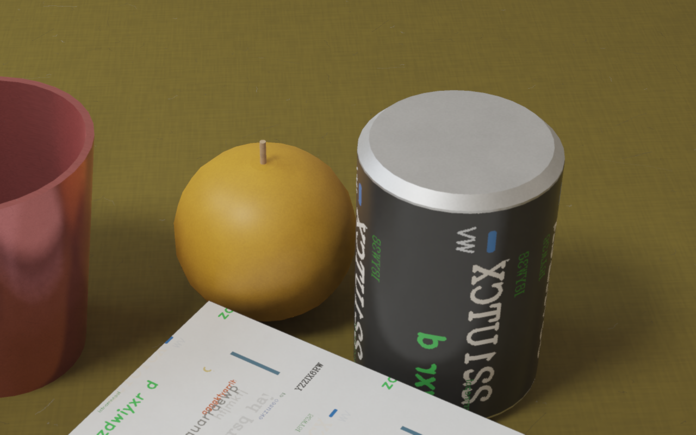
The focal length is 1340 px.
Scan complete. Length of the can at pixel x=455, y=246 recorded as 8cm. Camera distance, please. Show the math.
Real span = 8.0 cm, as given
Opposite edges: (429, 393), (469, 90)
Span in the image = sqrt((469 - 429)^2 + (393 - 90)^2) = 306 px
Depth = focal length * real span / span in the image = 1340 * 8.0 / 306 = 35.0 cm
